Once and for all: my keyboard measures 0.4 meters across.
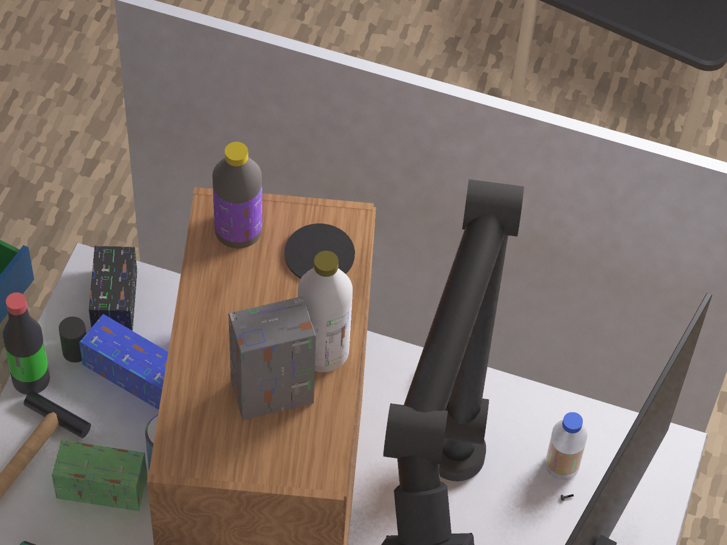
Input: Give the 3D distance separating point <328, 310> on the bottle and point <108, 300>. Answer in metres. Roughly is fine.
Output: 0.8
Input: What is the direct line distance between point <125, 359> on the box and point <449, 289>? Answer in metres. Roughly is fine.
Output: 0.7
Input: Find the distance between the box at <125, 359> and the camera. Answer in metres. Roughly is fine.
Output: 3.3
